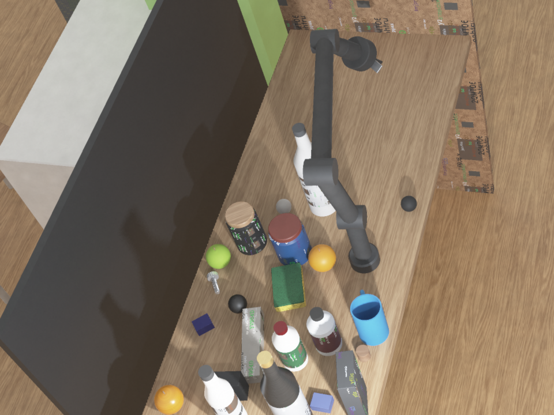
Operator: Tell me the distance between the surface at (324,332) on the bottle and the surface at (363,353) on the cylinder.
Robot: 0.11 m
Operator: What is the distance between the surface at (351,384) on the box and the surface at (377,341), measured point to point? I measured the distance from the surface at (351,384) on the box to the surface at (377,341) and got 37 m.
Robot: It looks closer to 0.24 m, so I'd double-check that 37 m.
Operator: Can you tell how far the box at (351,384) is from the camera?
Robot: 2.08 m
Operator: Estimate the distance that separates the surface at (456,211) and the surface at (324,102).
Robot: 1.31 m
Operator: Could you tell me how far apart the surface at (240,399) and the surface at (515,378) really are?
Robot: 1.03 m
